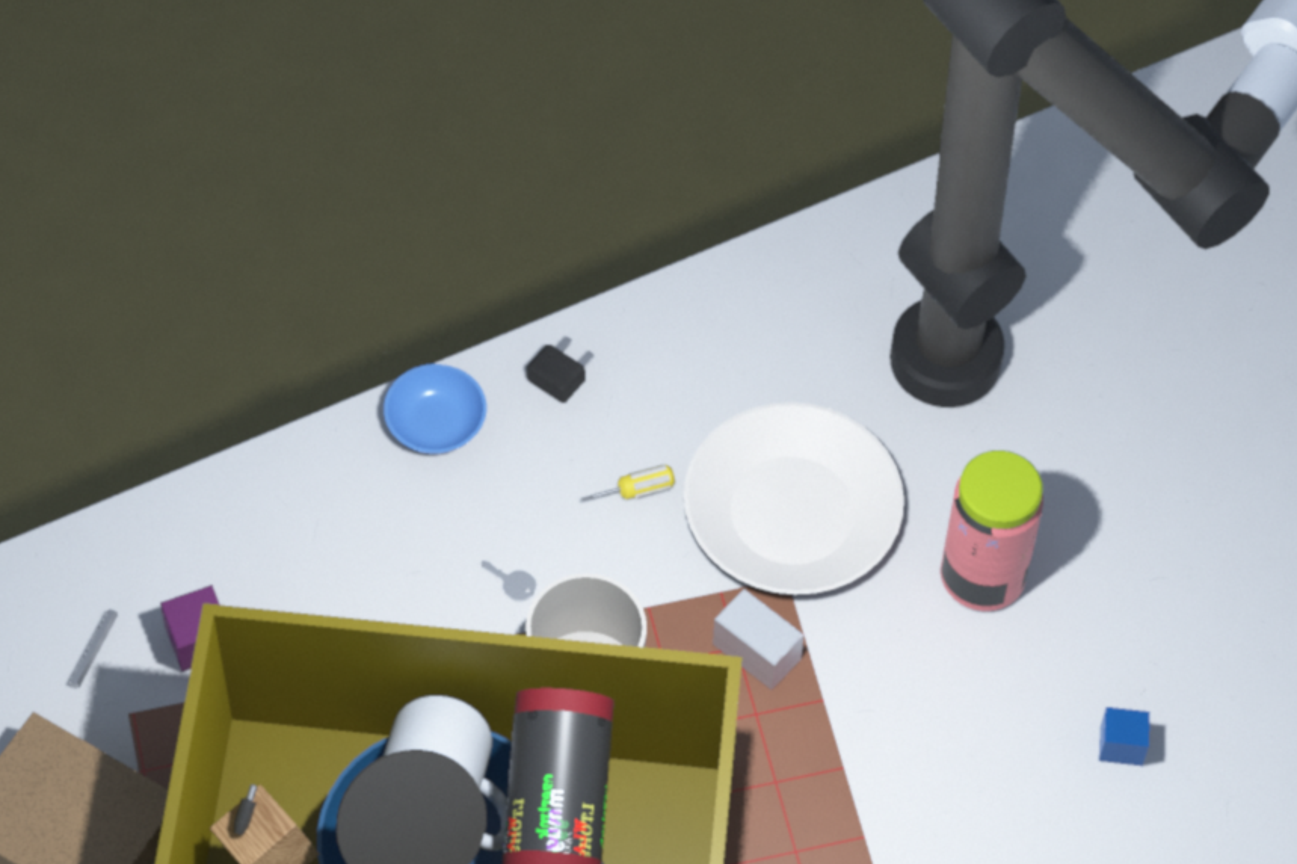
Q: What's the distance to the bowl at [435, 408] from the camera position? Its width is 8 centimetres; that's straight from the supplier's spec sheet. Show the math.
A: Physical span ≈ 8.0 cm (given)
Edge pixels: (384, 408), (485, 408)
Span in pixels = 485 − 384 = 101 px
Focal length ≈ 3600 px
Distance from the camera = focal length × physical span ÷ span in pixels = 3600 × 8.0 ÷ 101 = 285.1 cm
